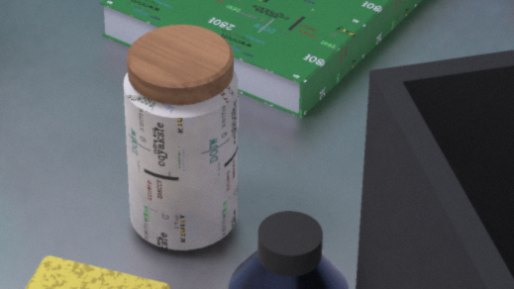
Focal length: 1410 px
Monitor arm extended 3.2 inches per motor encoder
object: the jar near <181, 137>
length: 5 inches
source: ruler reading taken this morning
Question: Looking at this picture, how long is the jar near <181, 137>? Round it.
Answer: 5 inches

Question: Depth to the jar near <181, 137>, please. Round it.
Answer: about 29 inches

